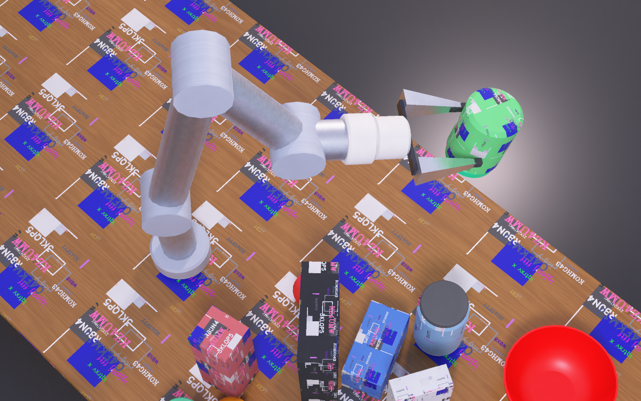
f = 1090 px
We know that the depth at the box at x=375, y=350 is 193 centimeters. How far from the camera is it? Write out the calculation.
Depth = 193.0 cm (from the question)
Answer: 193.0 cm
